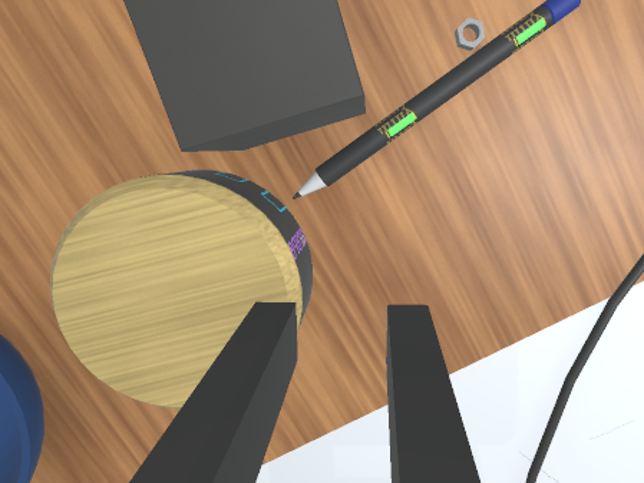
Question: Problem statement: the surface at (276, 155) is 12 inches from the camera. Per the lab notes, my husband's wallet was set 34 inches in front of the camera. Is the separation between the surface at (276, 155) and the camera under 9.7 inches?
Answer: No

